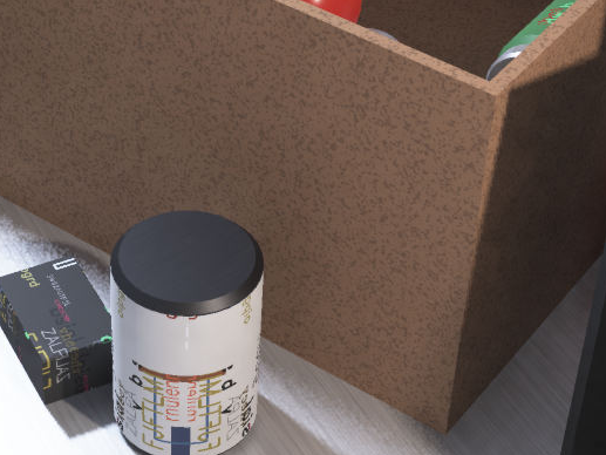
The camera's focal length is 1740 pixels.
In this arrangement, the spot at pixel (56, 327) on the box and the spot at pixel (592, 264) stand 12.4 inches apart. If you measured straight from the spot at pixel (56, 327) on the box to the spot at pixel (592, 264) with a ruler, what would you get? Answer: 12.4 inches
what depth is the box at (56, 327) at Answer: It's 35.6 inches away.
